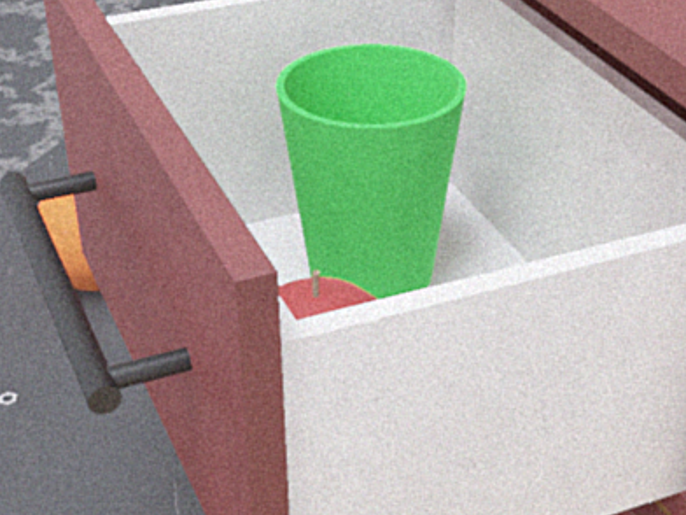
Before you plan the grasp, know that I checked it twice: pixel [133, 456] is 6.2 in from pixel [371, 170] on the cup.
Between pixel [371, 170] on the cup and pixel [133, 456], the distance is 6.2 in.
